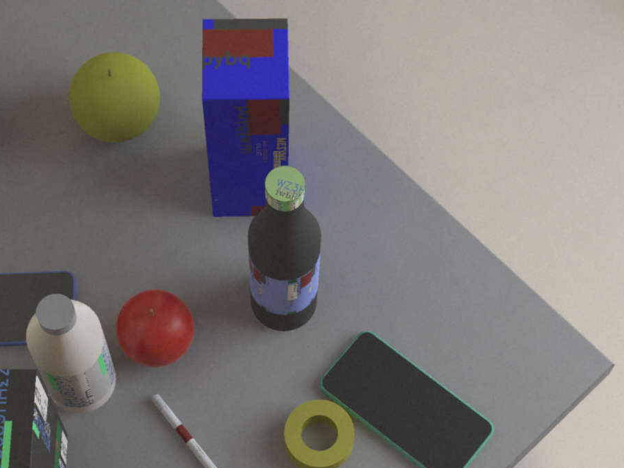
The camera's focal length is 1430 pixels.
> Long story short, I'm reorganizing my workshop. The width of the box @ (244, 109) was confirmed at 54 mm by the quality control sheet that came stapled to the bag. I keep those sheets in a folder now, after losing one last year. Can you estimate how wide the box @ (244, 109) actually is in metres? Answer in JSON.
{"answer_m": 0.054}
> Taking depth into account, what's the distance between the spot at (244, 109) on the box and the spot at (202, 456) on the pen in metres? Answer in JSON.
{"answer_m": 0.237}
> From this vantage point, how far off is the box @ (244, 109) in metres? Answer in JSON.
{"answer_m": 0.9}
